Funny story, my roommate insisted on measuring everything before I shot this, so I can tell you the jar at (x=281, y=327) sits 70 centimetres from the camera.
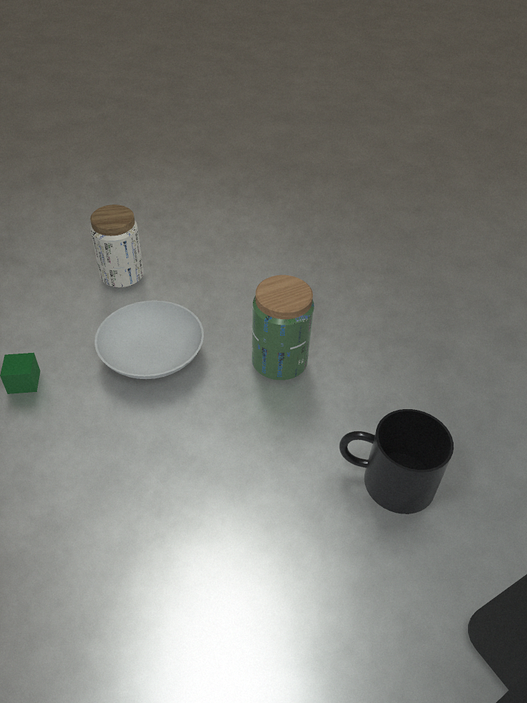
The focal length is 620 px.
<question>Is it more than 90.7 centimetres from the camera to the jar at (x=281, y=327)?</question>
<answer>no</answer>
